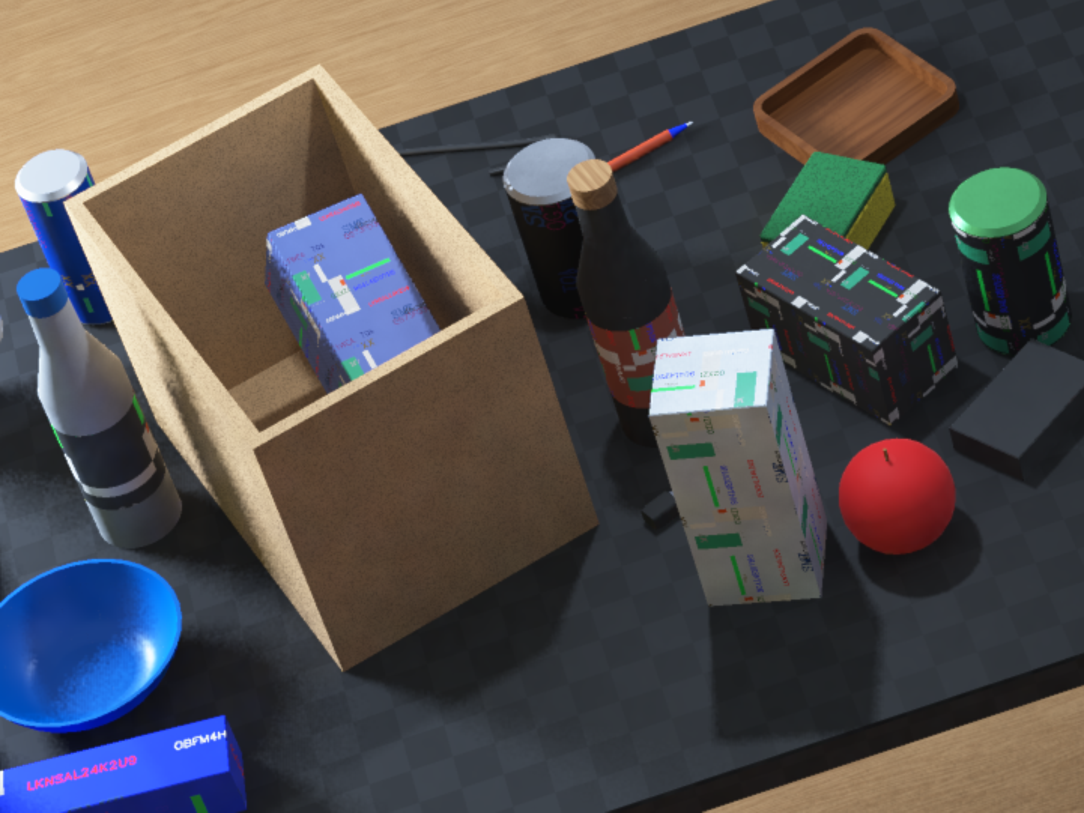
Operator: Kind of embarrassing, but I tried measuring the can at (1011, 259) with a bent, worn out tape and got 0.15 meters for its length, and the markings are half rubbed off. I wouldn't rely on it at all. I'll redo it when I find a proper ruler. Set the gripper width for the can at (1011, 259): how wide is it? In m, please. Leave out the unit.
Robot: 0.07
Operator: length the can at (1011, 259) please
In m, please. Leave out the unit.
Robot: 0.12
